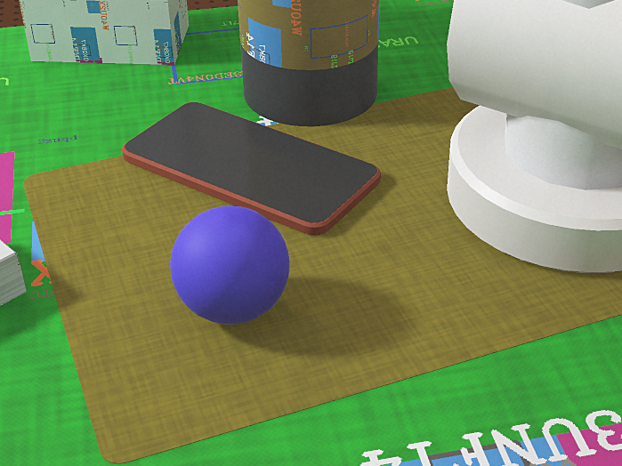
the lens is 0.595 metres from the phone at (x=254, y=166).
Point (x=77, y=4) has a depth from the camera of 0.685 metres.
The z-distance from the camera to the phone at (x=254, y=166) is 0.595 metres.
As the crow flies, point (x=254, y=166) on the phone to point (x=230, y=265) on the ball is 0.138 metres.
